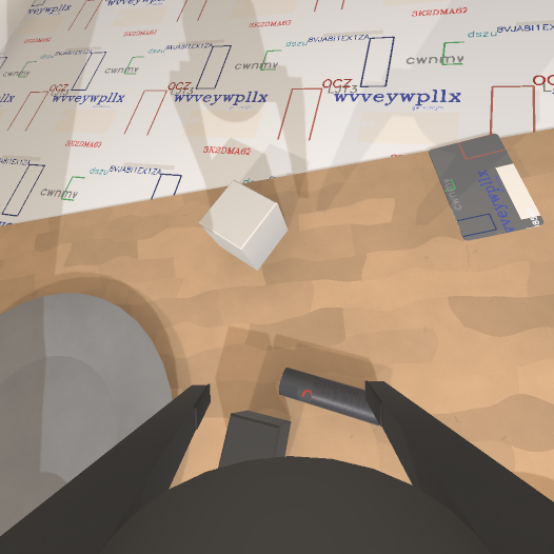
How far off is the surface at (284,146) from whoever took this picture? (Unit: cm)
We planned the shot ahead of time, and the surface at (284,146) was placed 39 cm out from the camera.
39
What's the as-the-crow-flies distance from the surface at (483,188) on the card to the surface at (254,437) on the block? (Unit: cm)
31.5
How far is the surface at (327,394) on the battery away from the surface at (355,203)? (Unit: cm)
19.7
